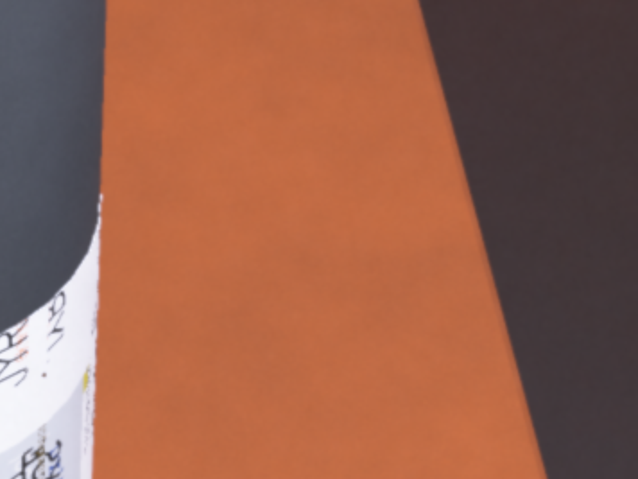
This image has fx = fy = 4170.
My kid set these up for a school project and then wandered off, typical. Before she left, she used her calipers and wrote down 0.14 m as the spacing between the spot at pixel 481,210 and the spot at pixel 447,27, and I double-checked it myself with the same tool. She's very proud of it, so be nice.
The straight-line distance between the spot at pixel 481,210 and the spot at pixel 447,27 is 0.14 m.
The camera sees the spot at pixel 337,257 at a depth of 1 m.
